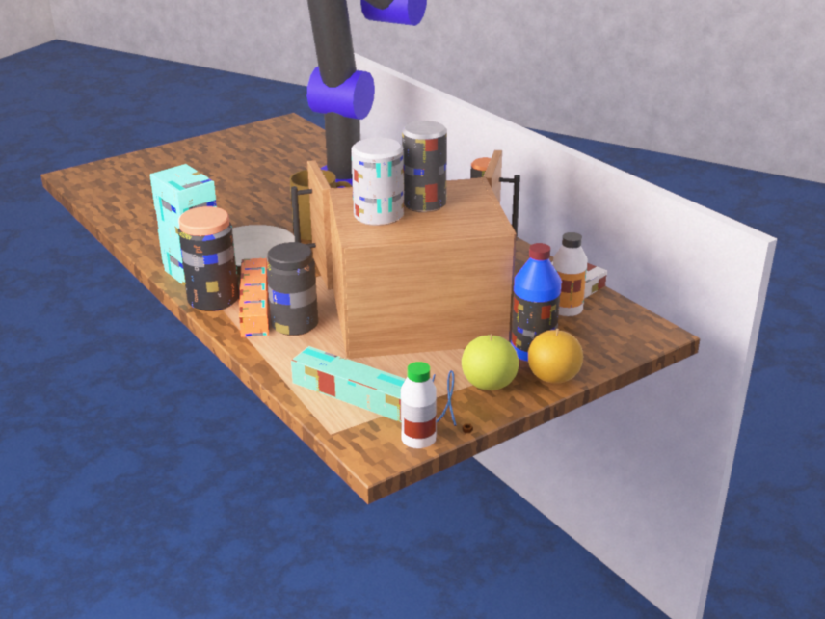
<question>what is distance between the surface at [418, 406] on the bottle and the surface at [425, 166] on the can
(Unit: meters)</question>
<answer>0.38 metres</answer>
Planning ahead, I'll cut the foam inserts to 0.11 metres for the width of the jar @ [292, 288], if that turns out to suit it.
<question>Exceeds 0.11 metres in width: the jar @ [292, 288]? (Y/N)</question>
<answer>N</answer>
